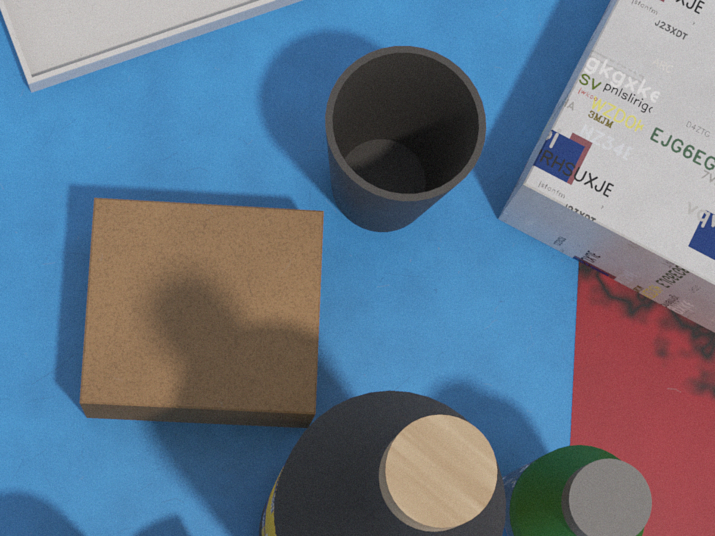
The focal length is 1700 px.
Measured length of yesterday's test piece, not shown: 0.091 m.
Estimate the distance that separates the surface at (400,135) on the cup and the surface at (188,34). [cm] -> ~10.8 cm
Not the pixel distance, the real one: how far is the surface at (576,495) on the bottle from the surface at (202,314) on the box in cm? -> That's roughly 18.8 cm.
